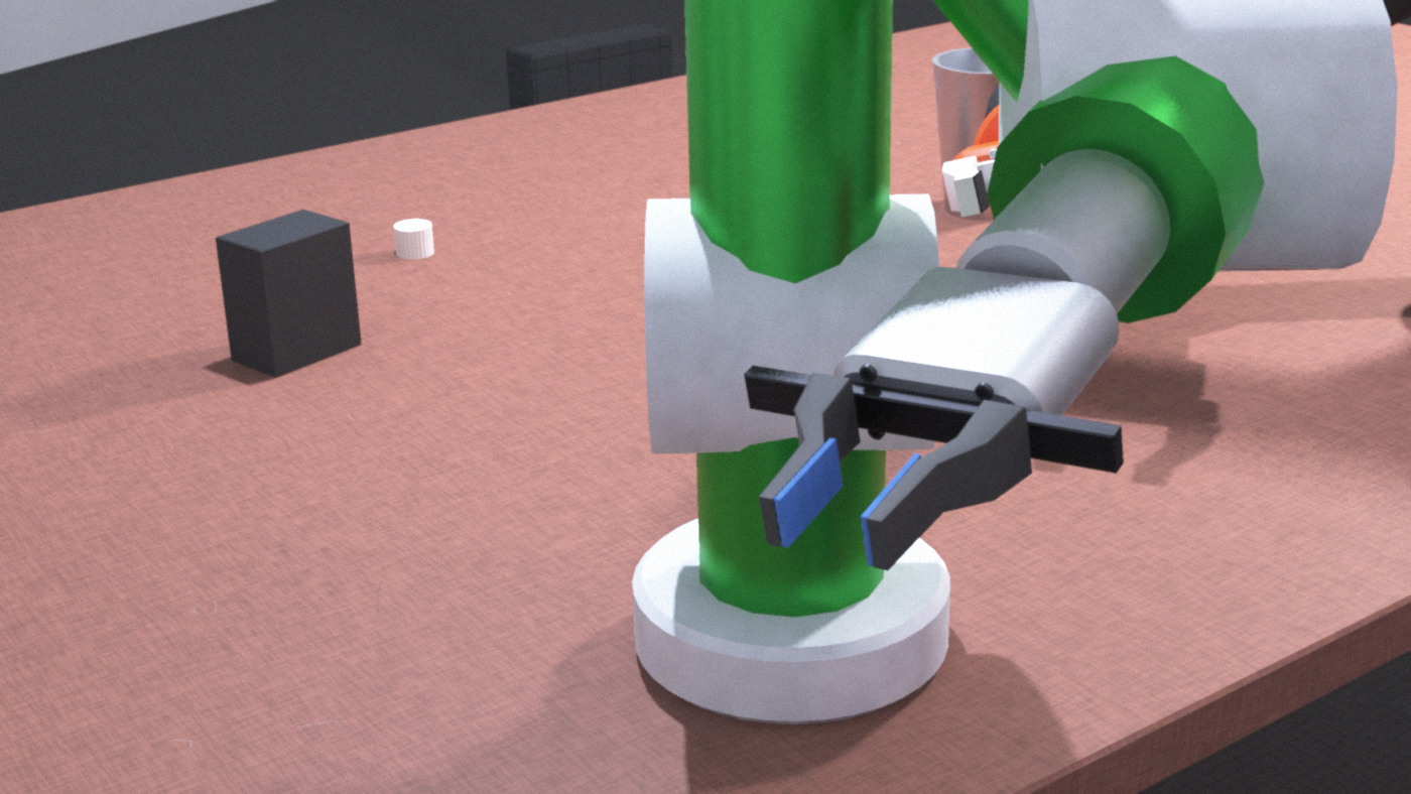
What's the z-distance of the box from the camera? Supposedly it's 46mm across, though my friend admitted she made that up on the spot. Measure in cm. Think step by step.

Physical span ≈ 7.4 cm
Edges: (224, 302), (355, 284)
Span in the image = √((355 - 224)² + (302 - 284)²) = 132 px
Focal length ≈ 1930 px
Distance from the camera = focal length × physical span / span in the image = 1930 × 7.4 / 132 = 108.2 cm
